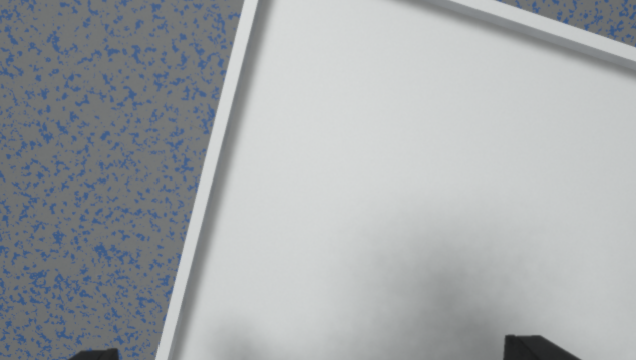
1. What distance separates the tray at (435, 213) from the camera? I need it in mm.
163 mm
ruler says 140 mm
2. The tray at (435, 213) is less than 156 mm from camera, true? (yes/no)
yes
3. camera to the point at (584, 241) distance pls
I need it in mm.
142 mm
